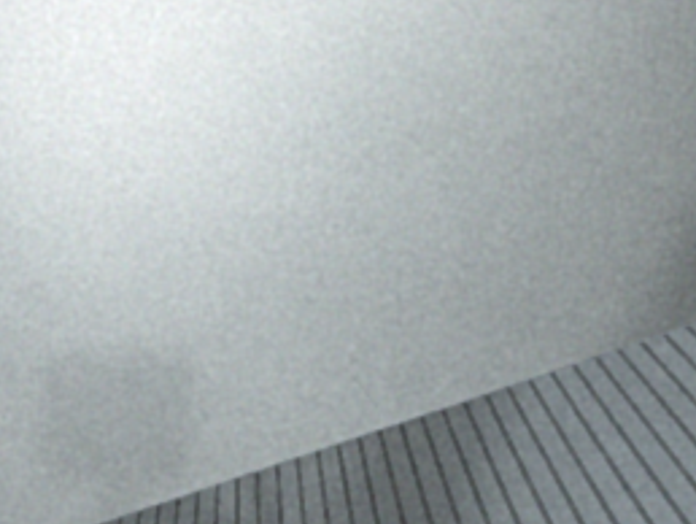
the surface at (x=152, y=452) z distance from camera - 45.4 centimetres
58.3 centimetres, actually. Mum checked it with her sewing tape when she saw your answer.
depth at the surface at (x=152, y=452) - 58.3 centimetres
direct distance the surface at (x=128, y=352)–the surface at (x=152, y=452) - 6.4 centimetres
